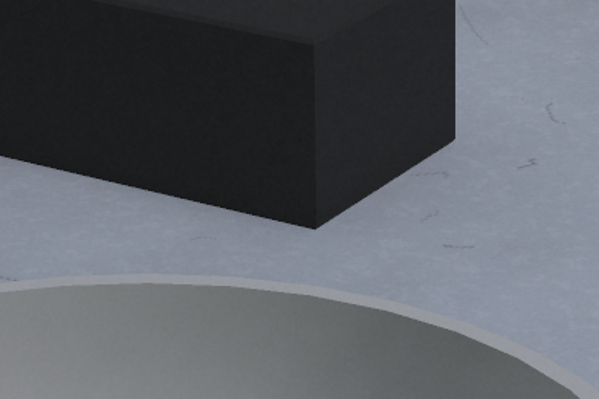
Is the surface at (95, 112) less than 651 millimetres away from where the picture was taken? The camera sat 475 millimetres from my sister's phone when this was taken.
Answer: Yes
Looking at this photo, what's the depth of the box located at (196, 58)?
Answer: It's 532 millimetres away.
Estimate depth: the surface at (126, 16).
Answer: About 537 millimetres.
